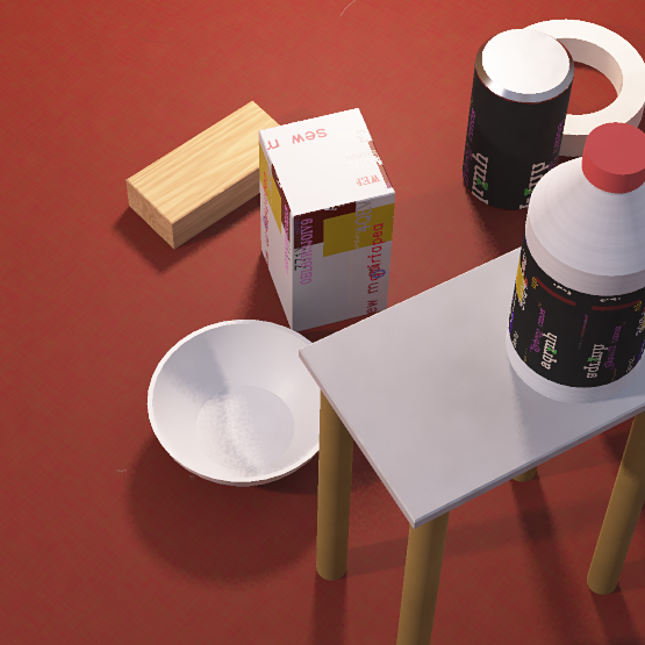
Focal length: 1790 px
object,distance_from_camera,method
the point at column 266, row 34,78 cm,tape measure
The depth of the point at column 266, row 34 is 78 cm.
